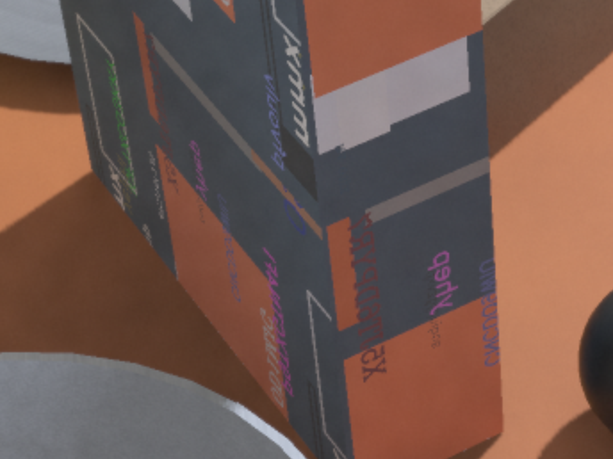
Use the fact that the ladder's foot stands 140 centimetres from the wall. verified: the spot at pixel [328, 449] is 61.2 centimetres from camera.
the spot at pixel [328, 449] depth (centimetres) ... 61.2
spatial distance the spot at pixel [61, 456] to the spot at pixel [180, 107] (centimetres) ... 10.2
